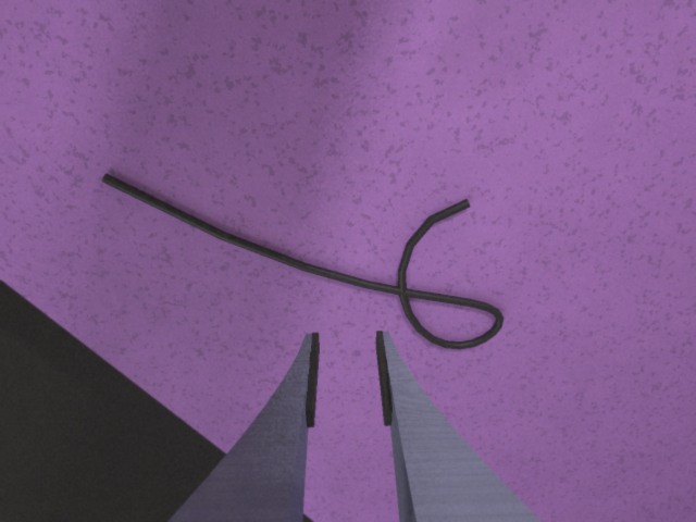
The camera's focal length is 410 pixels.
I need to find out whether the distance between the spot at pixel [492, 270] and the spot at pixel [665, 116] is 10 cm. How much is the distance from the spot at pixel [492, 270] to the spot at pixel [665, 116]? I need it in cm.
12.2 cm
